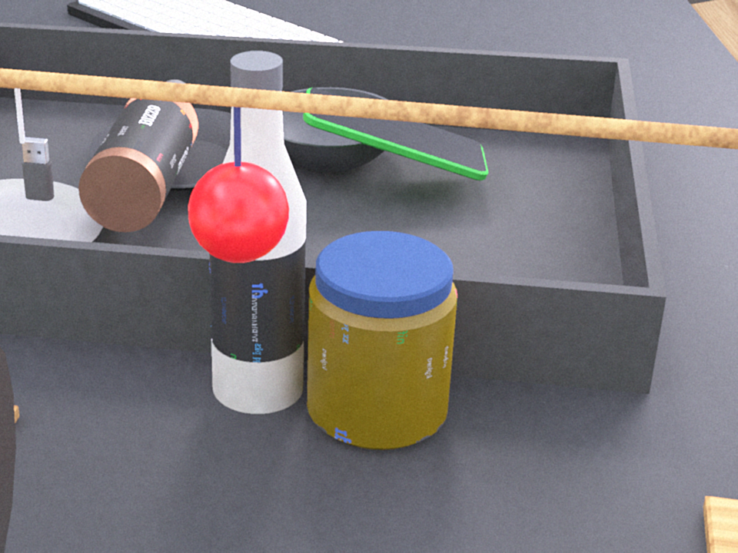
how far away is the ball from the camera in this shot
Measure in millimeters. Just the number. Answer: 654
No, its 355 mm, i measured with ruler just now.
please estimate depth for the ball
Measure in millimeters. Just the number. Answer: 355
